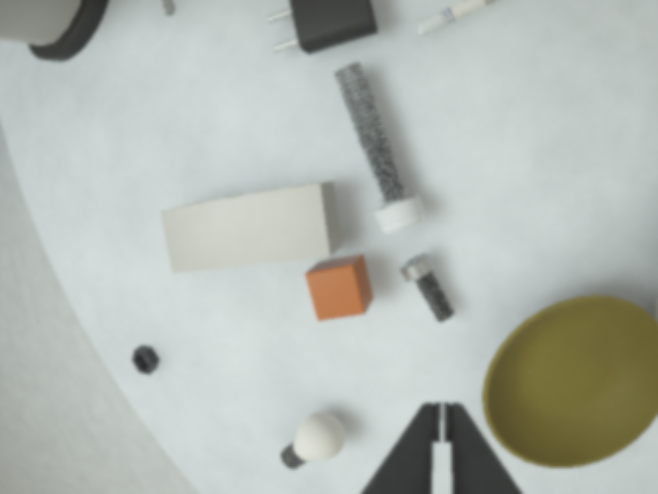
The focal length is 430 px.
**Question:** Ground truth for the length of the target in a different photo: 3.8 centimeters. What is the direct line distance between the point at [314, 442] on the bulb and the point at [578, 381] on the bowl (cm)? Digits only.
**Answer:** 16.9

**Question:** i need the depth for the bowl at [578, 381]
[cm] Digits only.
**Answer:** 22.1

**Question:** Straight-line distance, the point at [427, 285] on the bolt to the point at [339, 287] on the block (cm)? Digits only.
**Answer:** 4.7

